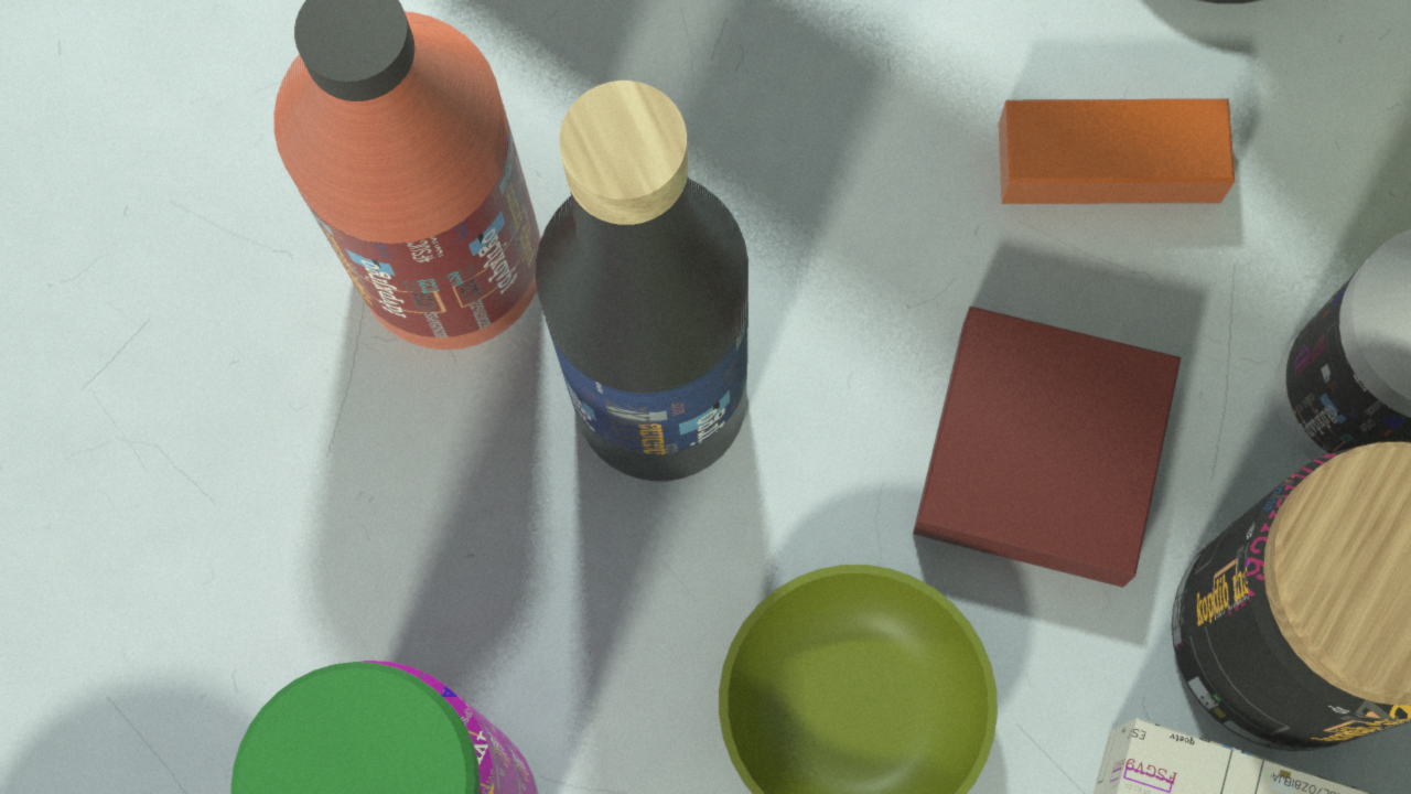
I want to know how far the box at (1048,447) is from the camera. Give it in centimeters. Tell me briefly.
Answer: It's roughly 65.3 cm from the lens.
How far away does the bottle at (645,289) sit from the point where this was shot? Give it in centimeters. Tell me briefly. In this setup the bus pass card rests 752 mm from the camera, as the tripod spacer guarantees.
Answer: 51.3 cm.
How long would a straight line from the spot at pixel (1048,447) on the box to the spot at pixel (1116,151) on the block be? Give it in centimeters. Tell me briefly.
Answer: Around 10.9 cm.
